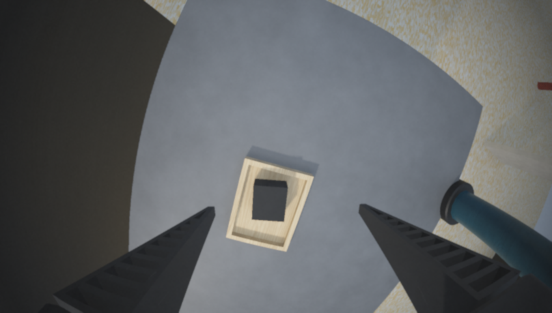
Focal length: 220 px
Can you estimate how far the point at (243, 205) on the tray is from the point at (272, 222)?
approx. 50 millimeters
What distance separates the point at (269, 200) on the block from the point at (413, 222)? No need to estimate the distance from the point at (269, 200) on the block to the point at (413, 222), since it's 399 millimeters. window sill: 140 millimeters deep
399 millimeters
